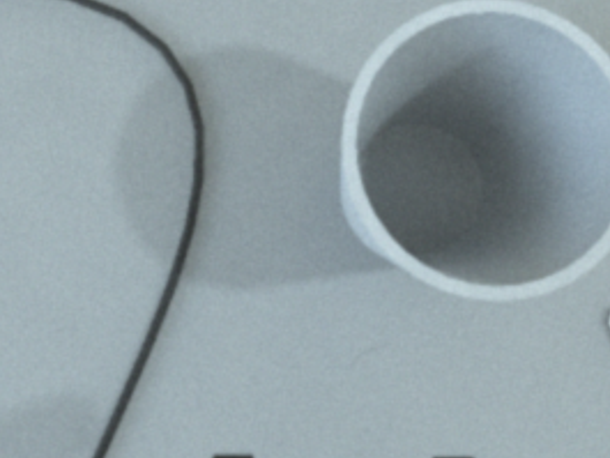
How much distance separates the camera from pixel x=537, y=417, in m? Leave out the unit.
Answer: 0.243
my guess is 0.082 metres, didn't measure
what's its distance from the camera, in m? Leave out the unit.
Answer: 0.243
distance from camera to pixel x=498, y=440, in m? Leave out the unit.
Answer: 0.242
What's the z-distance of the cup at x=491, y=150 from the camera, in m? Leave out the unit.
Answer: 0.232
